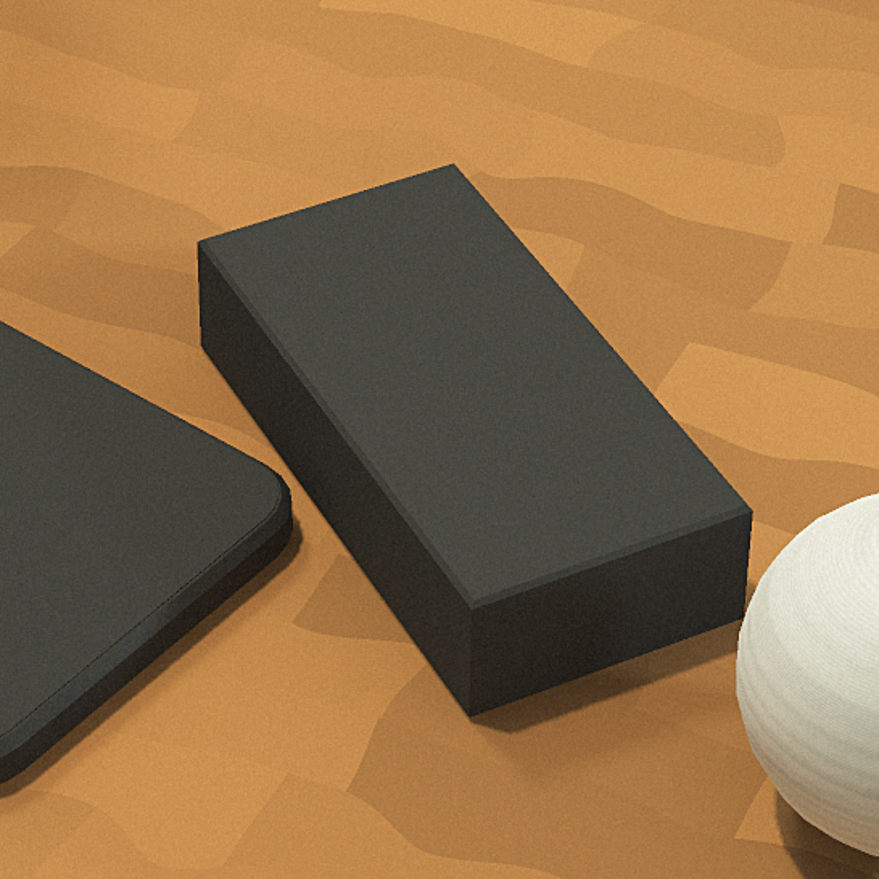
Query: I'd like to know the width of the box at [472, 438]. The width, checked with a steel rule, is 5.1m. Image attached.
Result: About 0.049m, going by the photo. Is 5.1m a typo?
